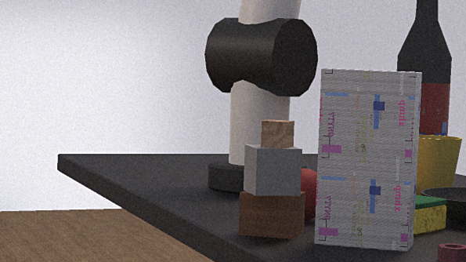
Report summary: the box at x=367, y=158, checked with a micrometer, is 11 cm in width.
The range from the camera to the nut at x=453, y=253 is 108 cm.
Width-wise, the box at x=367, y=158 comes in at 11 cm.
